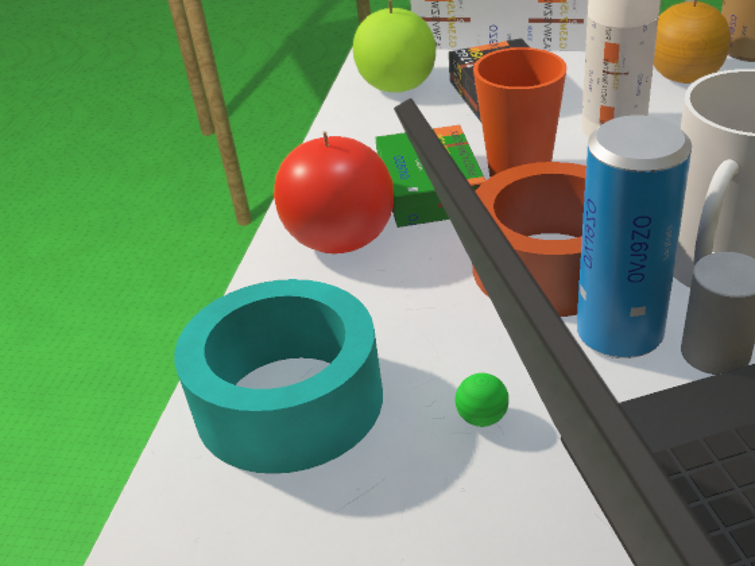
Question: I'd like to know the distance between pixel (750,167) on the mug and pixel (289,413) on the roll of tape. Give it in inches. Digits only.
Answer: 11.4

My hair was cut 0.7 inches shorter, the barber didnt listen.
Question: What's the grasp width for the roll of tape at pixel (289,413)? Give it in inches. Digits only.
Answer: 4

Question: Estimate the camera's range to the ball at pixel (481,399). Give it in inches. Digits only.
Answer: 19.4

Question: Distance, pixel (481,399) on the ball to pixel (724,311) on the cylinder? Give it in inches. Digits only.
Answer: 5.6

